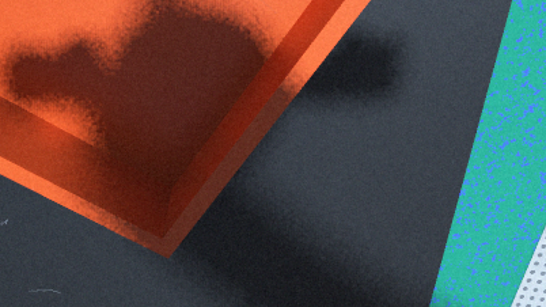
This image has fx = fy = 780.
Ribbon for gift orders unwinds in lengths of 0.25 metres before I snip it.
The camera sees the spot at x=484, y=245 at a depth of 0.36 metres.
